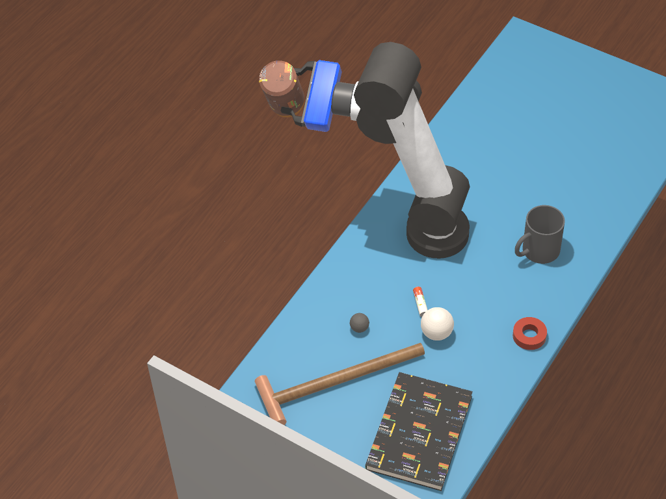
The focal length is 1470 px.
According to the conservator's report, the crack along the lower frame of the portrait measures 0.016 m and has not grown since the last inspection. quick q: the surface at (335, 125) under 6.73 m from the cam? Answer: Yes
